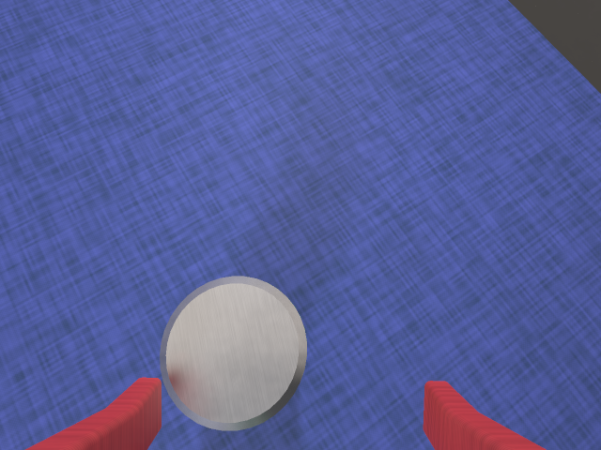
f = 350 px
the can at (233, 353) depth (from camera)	6 in.
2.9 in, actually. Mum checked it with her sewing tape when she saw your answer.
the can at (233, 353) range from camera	2.9 in.
